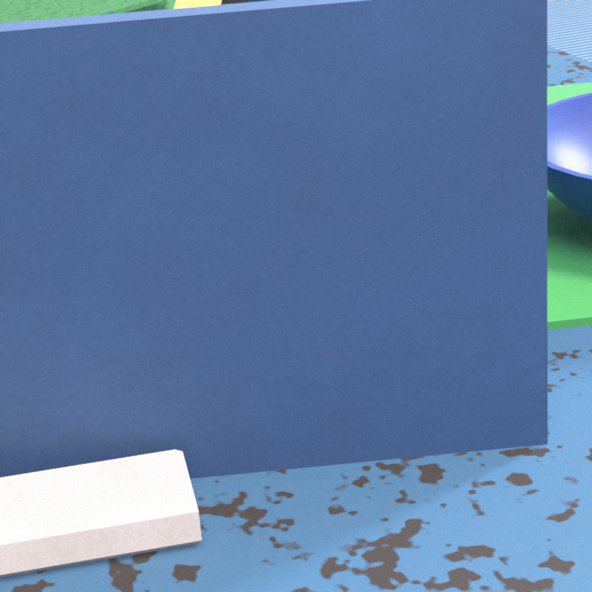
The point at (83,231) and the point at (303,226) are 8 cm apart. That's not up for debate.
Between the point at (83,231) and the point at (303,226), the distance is 8 cm.
